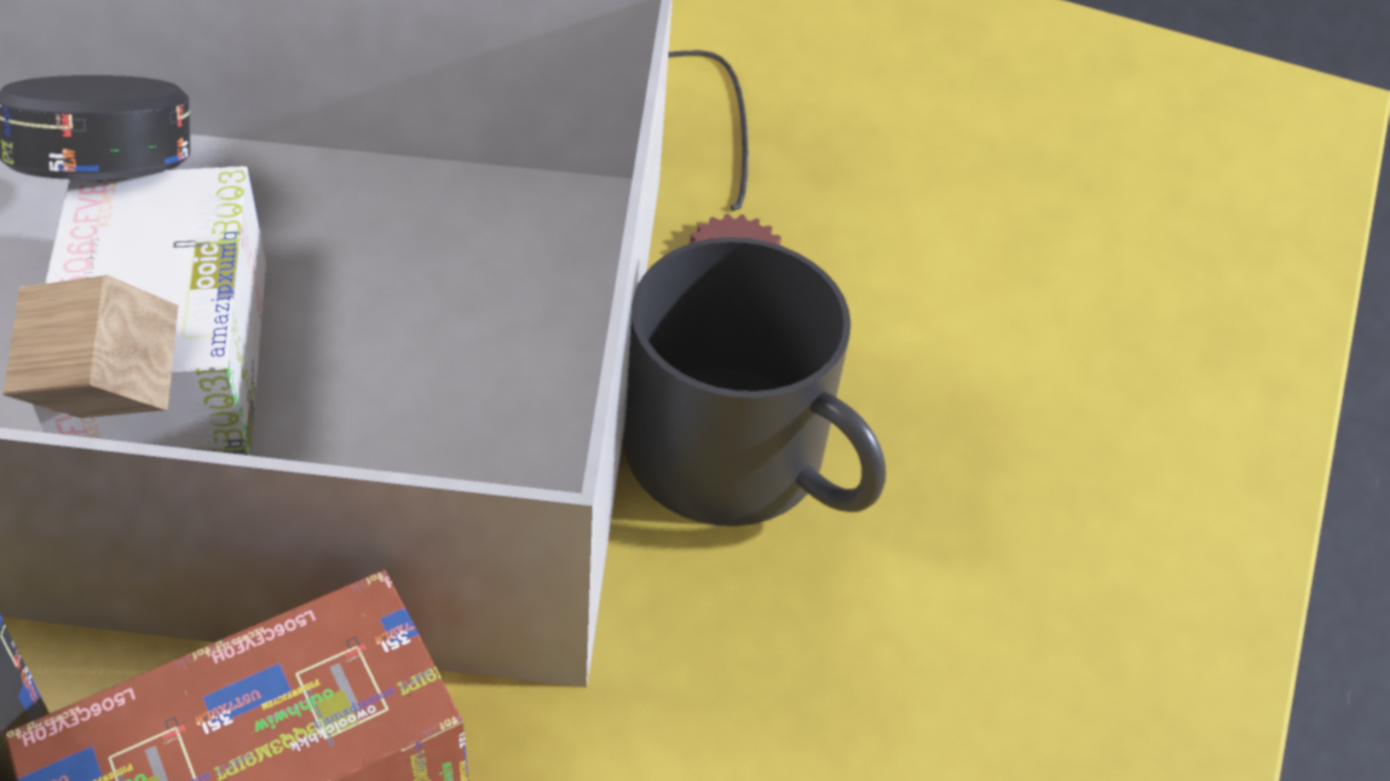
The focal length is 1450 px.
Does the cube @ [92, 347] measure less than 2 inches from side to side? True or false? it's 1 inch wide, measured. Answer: true
